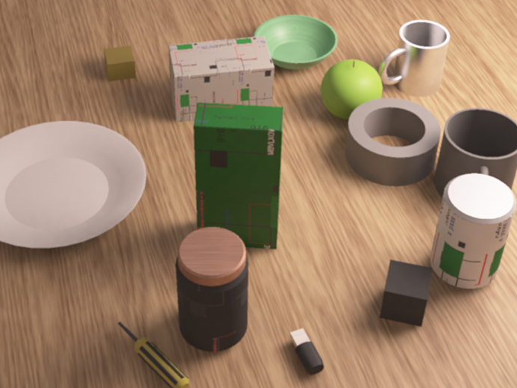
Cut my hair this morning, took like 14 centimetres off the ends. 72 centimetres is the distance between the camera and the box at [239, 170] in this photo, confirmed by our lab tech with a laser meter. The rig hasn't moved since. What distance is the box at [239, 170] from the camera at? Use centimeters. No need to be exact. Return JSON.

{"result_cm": 72}

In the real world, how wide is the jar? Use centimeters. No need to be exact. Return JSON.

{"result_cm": 5}

